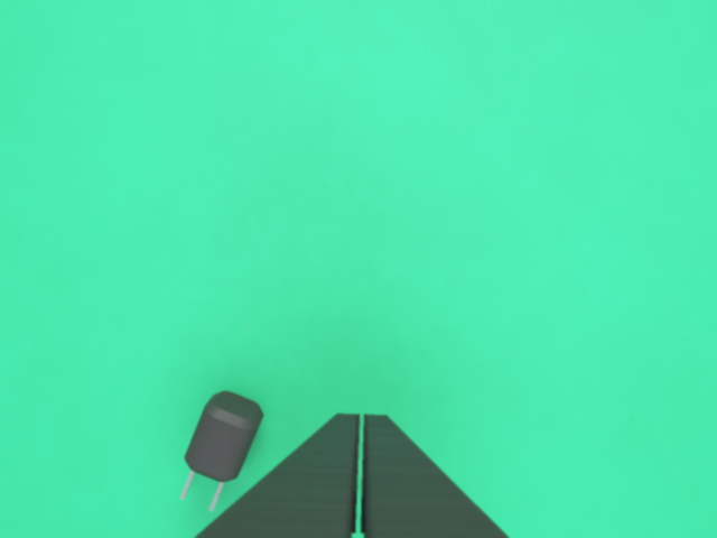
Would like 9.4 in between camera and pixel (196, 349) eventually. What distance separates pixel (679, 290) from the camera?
About 10.4 in
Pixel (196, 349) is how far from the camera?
About 10.7 in
